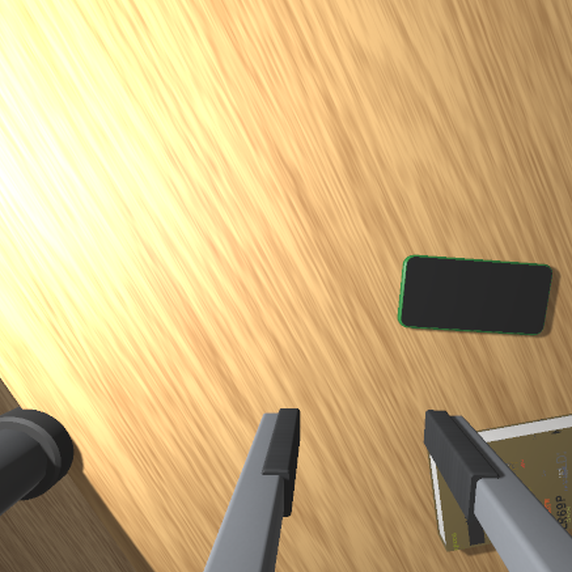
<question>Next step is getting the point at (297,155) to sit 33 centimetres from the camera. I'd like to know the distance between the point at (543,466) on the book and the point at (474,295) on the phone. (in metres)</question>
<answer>0.197</answer>
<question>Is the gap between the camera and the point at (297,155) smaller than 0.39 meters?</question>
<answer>yes</answer>
